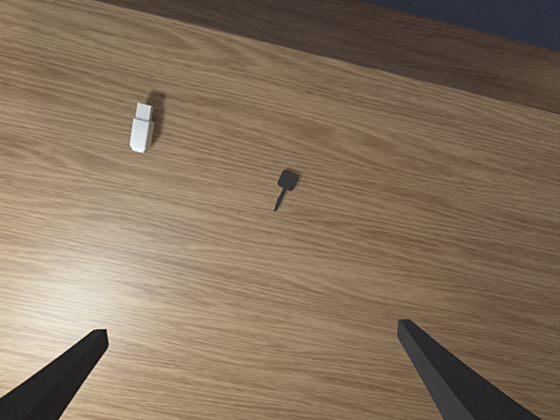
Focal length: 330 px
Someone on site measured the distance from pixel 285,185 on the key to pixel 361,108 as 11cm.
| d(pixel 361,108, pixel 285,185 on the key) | 11cm |
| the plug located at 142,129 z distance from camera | 33cm |
